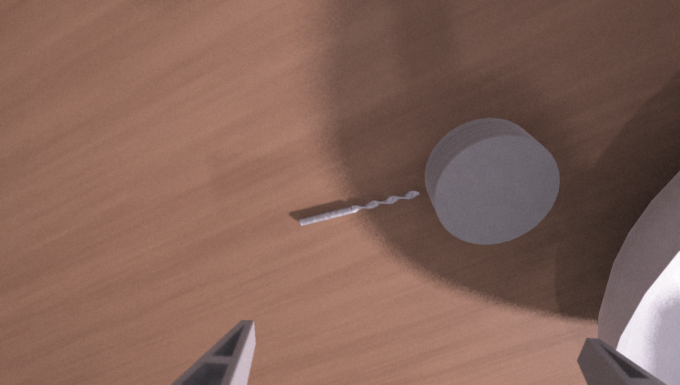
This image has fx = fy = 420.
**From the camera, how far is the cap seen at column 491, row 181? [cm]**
14.4 centimetres

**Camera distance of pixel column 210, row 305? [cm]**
19.2 centimetres

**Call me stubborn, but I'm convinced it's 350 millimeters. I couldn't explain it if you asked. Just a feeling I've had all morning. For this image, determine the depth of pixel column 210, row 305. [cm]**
19.2 centimetres

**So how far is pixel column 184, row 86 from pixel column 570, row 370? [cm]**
22.8 centimetres

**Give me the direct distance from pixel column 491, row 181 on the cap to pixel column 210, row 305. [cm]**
13.3 centimetres

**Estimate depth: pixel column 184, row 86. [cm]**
14.5 centimetres

